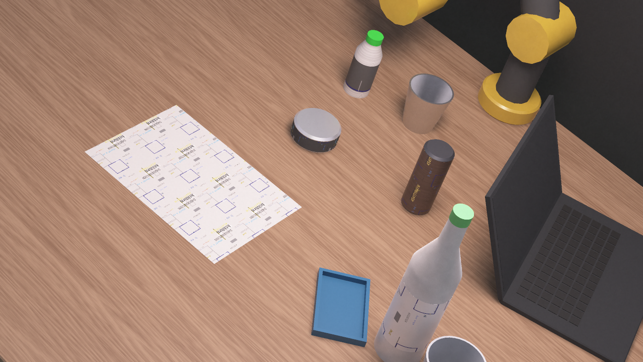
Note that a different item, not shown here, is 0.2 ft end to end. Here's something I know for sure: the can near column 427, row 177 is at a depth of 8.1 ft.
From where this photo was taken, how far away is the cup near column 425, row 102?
approximately 8.7 ft

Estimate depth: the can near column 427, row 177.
8.1 ft

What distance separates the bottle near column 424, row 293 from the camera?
approximately 6.9 ft

